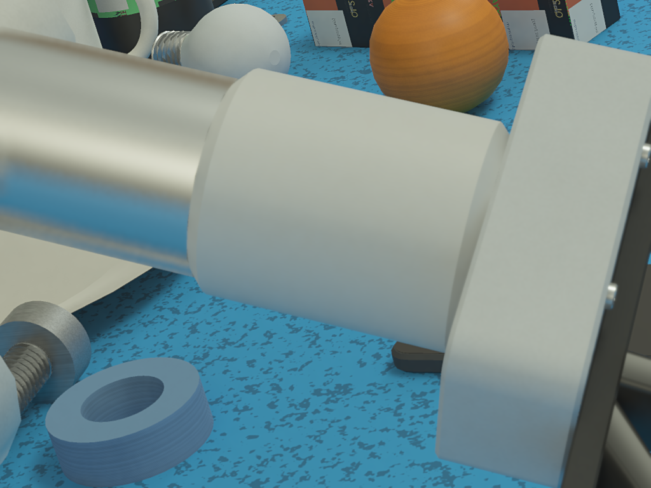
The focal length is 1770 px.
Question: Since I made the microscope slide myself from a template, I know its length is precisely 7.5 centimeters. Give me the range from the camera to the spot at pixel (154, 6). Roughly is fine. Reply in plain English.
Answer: The distance between the lens and the spot at pixel (154, 6) is 102 centimeters.

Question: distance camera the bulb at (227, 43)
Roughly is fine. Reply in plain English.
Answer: The bulb at (227, 43) has a depth from the camera of 94 centimeters.

